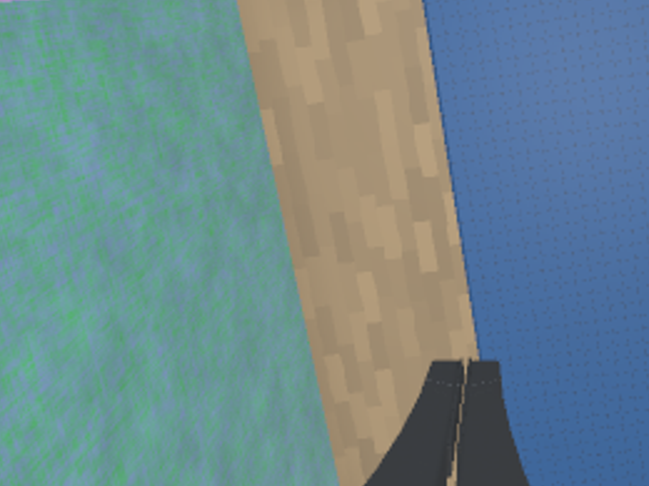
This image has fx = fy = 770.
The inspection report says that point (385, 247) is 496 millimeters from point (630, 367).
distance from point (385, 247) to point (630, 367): 496 millimeters
